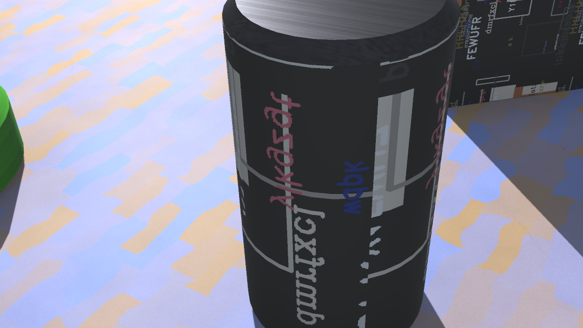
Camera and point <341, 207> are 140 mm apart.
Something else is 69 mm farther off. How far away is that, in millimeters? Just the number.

209

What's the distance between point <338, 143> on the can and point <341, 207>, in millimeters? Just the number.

16

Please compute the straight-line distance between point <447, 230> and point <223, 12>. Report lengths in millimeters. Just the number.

107

